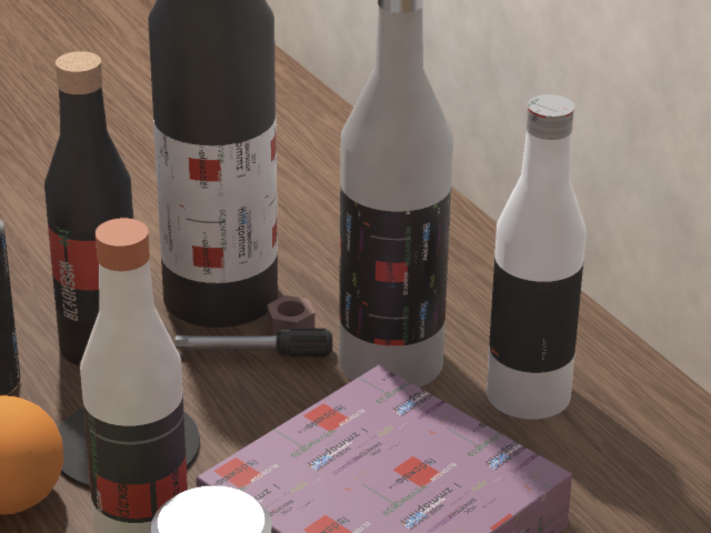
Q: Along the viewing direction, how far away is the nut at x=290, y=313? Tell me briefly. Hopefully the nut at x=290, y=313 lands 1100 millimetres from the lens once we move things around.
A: The camera is 1374 millimetres from the nut at x=290, y=313.
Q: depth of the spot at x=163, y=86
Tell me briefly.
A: Roughly 1273 millimetres from the viewpoint.
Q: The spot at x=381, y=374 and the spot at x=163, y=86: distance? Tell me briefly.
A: roughly 252 millimetres
